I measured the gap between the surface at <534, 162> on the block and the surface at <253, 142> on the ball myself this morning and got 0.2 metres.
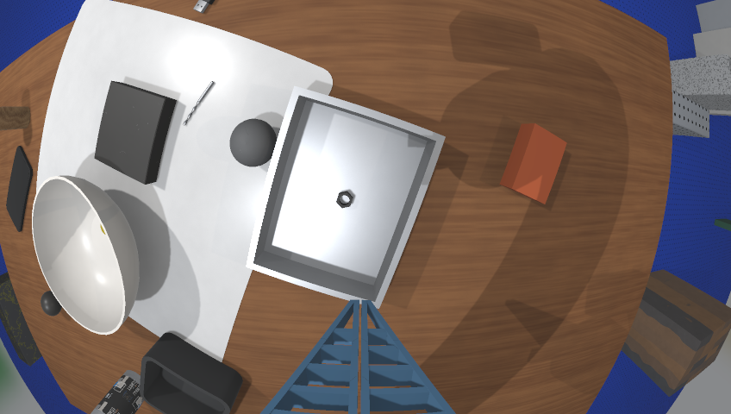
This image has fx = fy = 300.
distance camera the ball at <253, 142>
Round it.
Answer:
0.18 metres.
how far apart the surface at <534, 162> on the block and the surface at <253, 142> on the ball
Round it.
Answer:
The answer is 0.2 metres.
